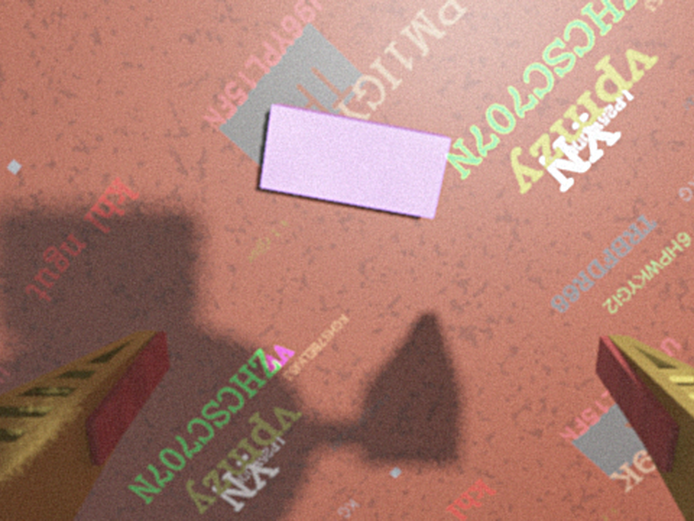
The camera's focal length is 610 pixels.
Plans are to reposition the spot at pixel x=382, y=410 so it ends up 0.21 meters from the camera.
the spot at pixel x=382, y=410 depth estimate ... 0.288 meters
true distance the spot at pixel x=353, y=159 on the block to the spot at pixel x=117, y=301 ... 0.125 meters
